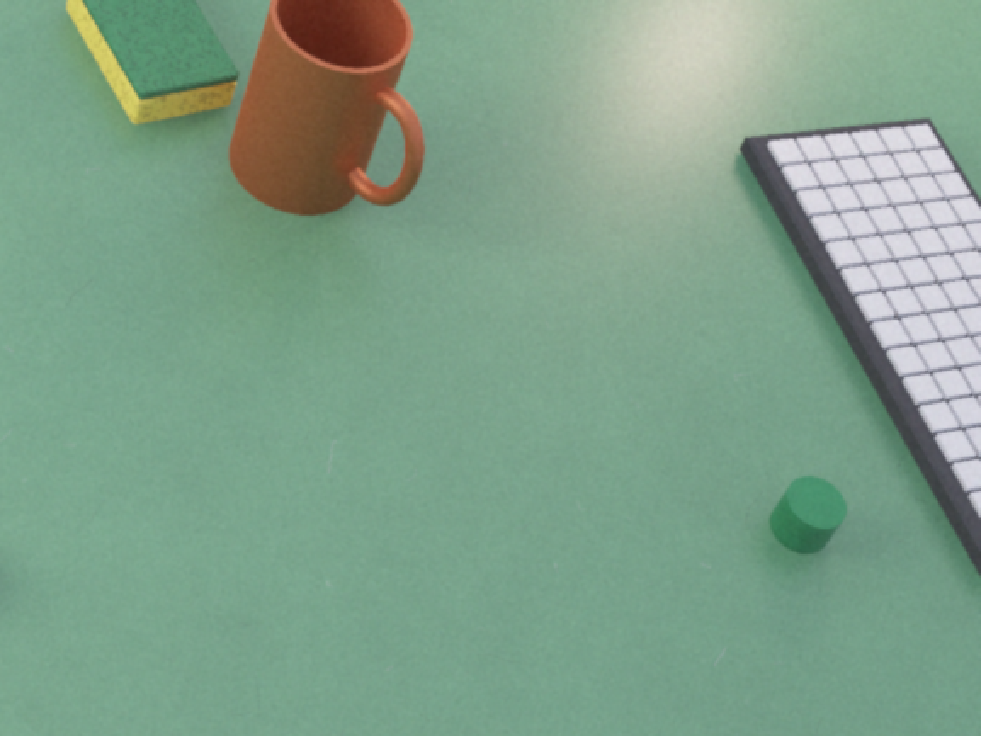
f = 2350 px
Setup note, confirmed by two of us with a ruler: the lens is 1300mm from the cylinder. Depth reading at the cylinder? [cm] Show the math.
Depth = 130.0 cm (given)
Answer: 130.0 cm
